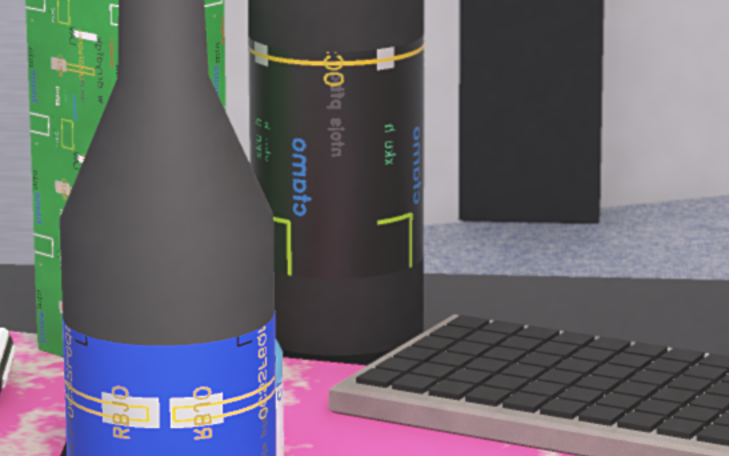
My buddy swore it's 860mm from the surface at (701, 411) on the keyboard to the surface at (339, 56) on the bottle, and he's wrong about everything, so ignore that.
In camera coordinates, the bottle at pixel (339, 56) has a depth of 1481mm.
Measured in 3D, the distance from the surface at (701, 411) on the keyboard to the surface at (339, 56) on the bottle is 252mm.
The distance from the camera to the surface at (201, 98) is 1053mm.
